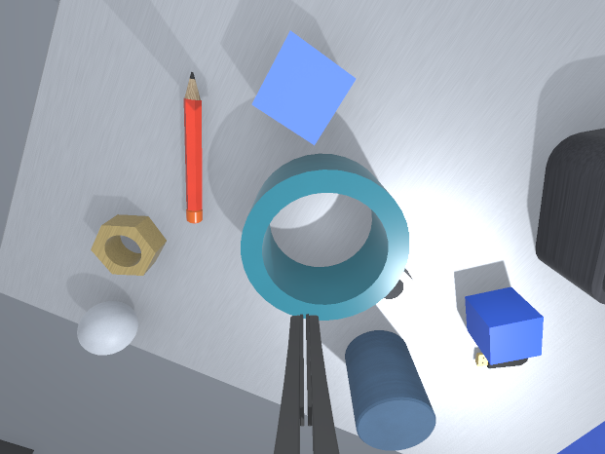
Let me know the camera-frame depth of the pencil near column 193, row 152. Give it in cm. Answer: 20.1cm
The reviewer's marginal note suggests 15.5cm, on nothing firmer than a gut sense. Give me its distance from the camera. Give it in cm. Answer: 20.1cm
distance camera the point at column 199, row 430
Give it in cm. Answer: 162.1cm
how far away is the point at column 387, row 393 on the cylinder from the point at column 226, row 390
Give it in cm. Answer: 151.6cm
